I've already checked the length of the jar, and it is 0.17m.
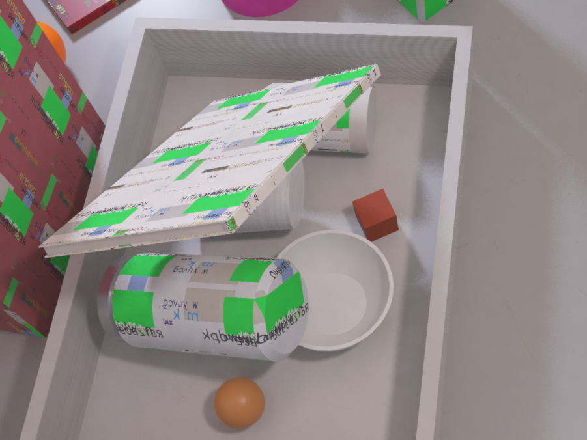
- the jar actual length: 0.17m.
